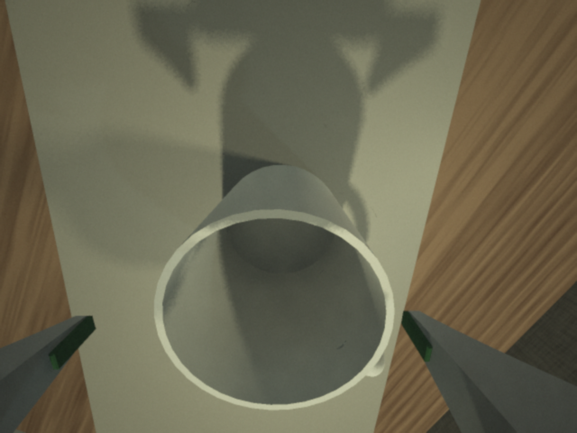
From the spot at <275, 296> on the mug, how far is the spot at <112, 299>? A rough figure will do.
~15 centimeters
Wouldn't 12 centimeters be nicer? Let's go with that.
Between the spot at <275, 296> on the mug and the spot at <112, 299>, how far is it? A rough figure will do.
~15 centimeters
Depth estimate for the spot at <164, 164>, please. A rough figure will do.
~19 centimeters
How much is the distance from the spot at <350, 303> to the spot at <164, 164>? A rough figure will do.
~16 centimeters
